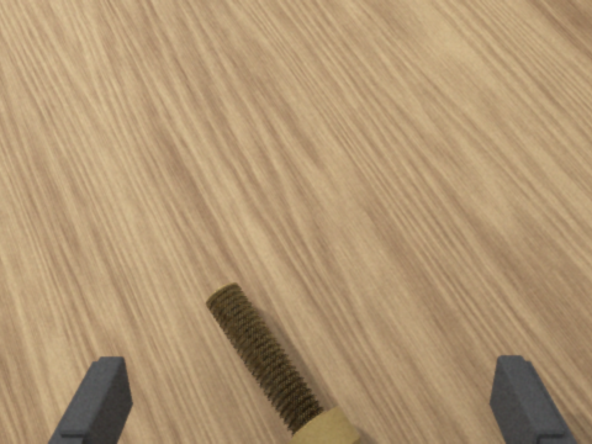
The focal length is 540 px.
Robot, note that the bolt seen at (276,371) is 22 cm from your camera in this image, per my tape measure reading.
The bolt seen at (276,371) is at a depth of 22 cm.
